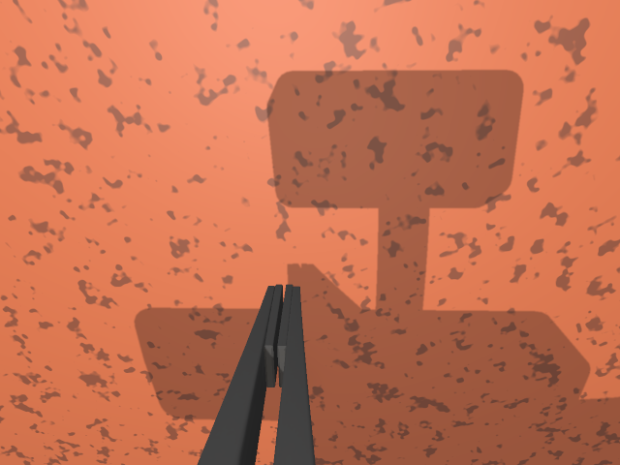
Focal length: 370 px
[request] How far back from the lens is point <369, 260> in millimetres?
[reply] 150mm, roughly.
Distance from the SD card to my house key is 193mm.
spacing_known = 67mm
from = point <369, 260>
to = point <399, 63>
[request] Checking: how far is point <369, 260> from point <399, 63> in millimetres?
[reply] 67mm
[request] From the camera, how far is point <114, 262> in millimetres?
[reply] The camera is 142mm from point <114, 262>.
